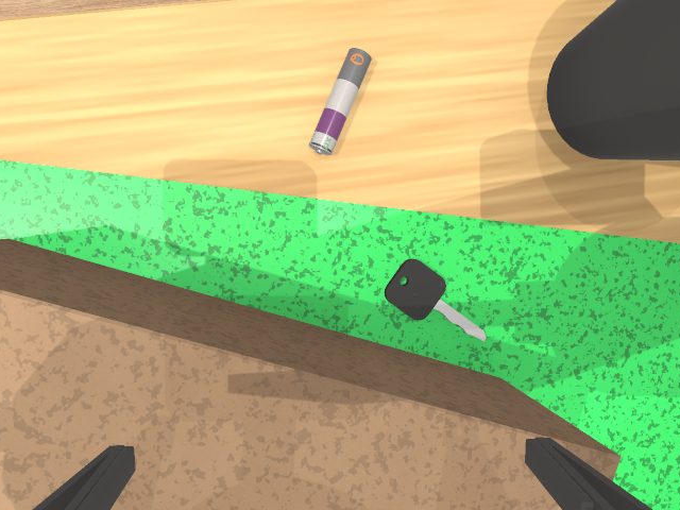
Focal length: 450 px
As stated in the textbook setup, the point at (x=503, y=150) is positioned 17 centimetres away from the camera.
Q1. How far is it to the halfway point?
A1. 8.5 centimetres

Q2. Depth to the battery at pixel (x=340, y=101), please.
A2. 15 centimetres

